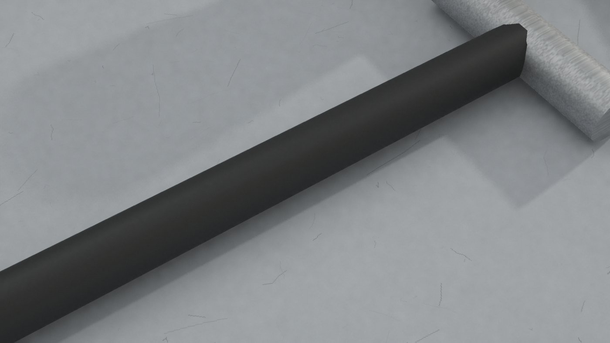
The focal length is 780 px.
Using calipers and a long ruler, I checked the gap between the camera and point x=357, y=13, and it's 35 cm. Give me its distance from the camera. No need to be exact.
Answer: 35 cm
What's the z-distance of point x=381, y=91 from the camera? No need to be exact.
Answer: 29 cm
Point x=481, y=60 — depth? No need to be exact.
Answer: 30 cm
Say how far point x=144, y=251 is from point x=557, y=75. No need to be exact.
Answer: 17 cm
